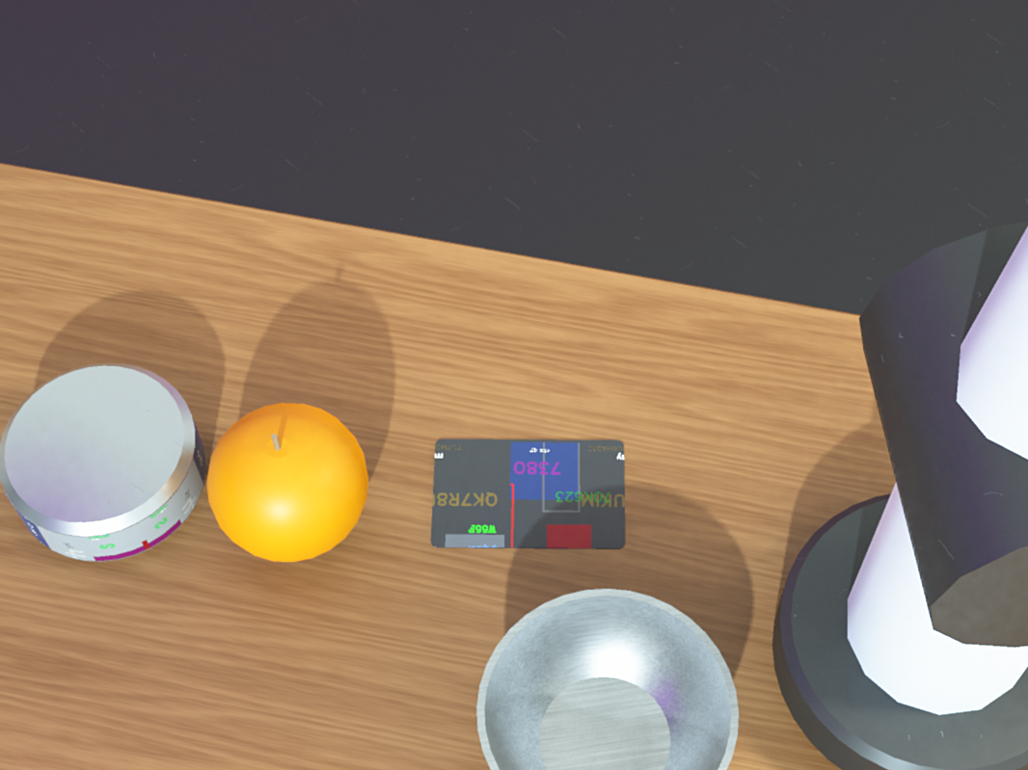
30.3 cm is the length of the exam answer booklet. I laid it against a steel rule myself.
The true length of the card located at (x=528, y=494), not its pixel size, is 8.6 cm.
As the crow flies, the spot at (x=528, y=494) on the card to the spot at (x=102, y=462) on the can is 18.6 cm.
